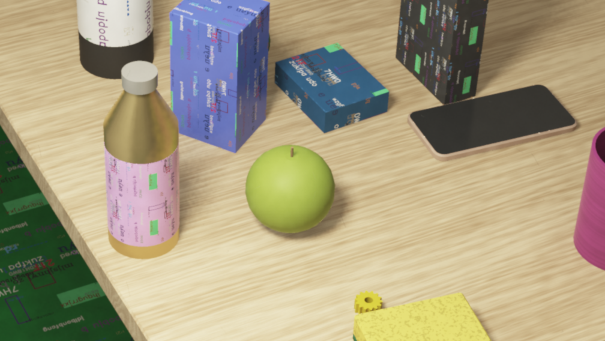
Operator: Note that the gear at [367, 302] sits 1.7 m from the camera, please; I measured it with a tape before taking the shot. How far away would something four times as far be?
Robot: 6.8 m
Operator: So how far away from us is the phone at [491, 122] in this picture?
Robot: 1.95 m
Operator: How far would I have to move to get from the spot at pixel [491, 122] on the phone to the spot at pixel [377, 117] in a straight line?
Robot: 0.14 m
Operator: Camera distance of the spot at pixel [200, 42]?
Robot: 1.82 m
